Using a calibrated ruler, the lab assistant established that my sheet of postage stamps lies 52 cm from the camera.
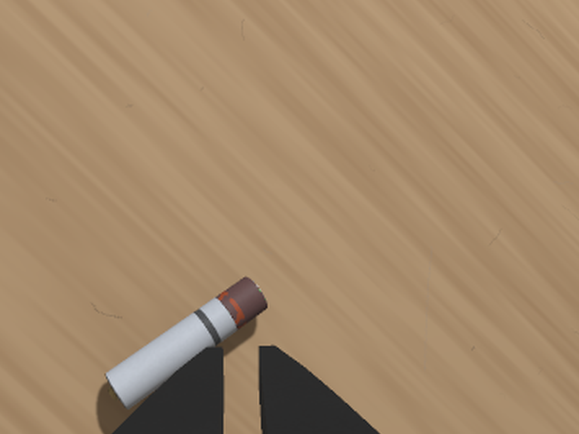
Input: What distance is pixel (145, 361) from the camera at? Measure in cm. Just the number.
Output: 14
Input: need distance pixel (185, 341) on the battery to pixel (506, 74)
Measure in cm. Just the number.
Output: 14
